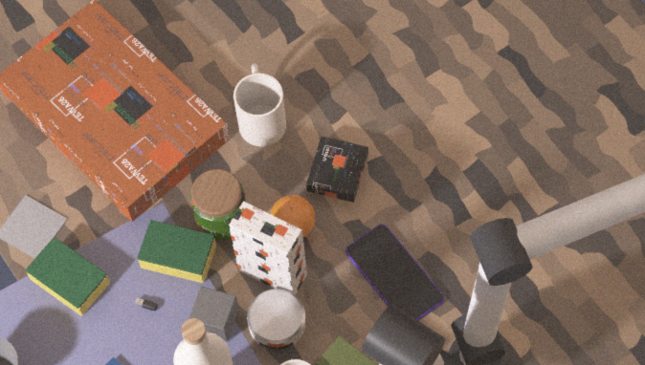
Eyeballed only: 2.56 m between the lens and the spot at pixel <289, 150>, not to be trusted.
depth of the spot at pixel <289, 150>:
2.43 m
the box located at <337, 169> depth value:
2.38 m
